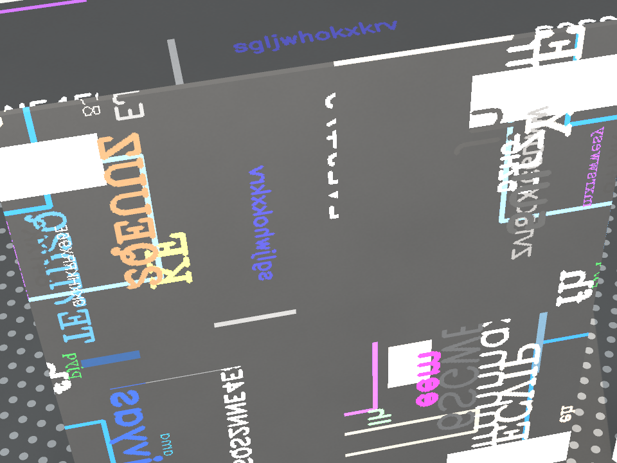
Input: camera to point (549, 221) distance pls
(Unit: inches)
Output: approx. 13.6 inches
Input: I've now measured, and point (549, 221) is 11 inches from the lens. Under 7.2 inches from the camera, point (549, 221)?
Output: no
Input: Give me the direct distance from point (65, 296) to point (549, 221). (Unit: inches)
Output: approx. 4.3 inches
